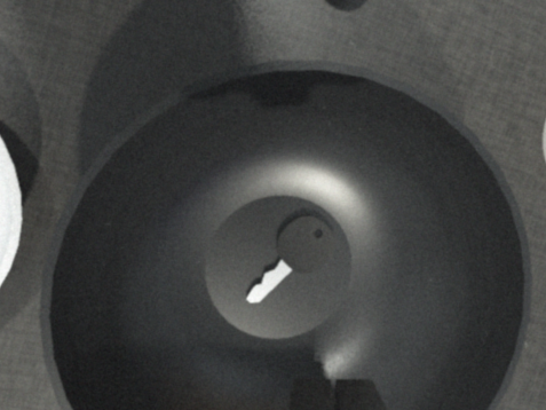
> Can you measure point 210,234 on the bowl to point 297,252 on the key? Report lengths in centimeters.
Approx. 3.9 cm
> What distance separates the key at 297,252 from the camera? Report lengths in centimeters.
Approx. 20.7 cm
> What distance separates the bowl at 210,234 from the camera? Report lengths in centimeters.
Approx. 20.4 cm
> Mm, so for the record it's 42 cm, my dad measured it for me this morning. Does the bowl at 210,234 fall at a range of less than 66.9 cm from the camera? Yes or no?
Yes
